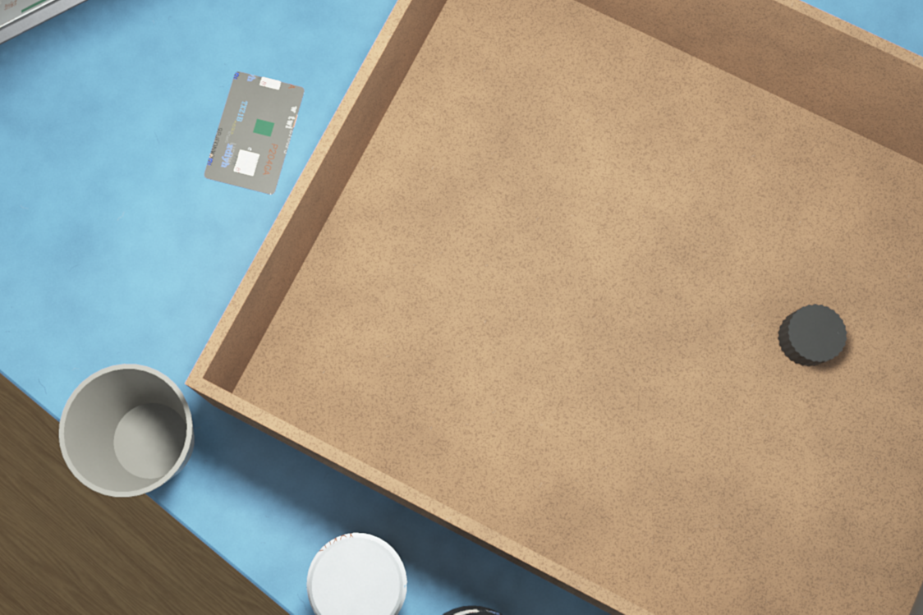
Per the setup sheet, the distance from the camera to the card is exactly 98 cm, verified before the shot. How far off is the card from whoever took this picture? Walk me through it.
Depth = 98.0 cm, as given
There's nothing to calculate: the depth is 98.0 cm.
